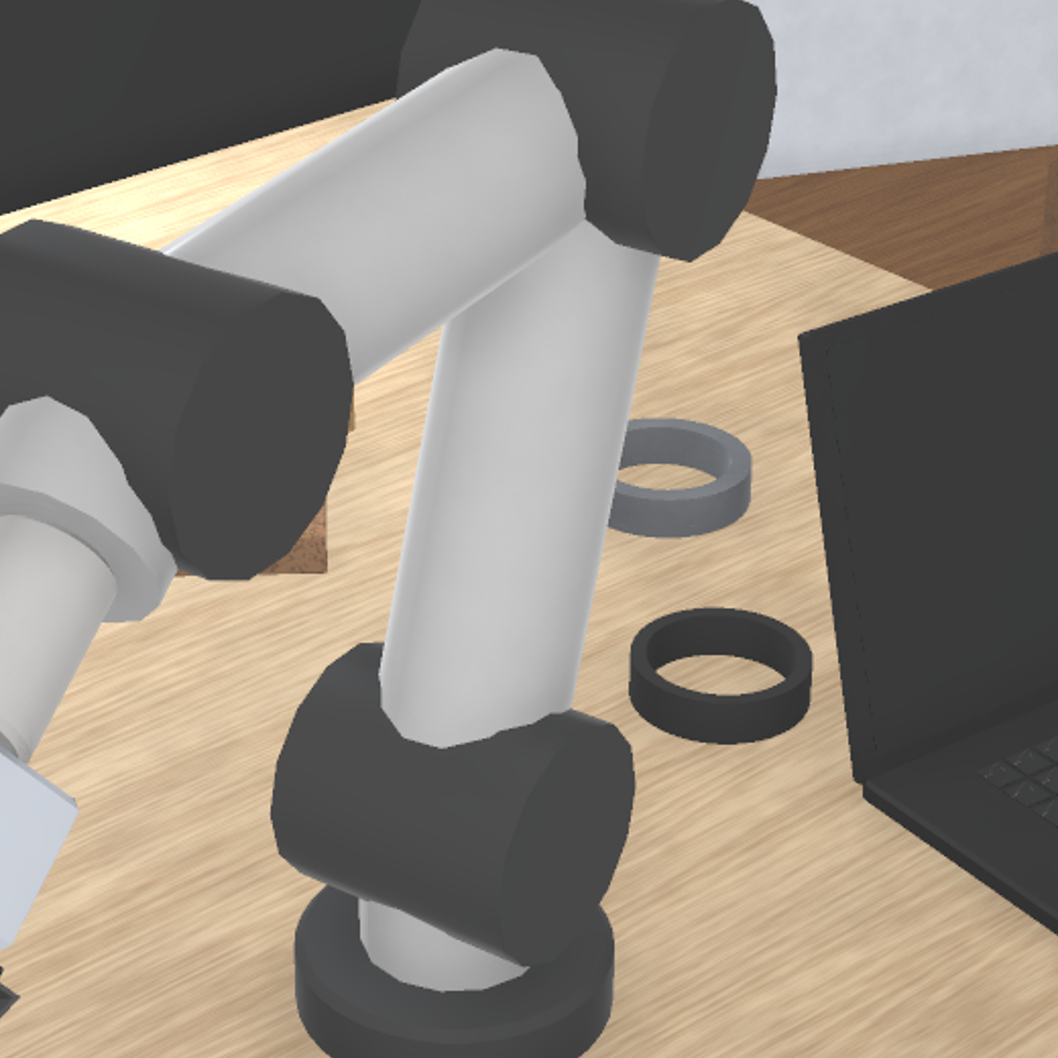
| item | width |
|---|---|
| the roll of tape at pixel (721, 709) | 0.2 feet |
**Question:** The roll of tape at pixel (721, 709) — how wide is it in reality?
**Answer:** 0.2 feet

